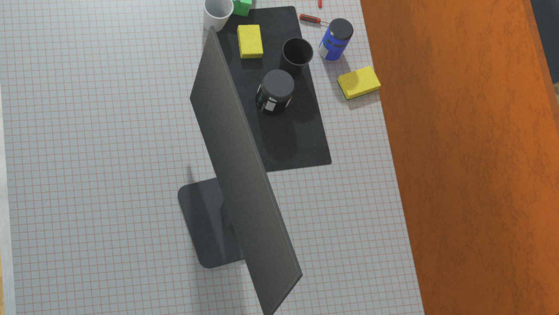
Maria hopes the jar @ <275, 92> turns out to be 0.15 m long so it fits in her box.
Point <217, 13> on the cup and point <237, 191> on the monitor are 0.64 m apart.
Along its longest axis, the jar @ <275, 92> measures 0.12 m.
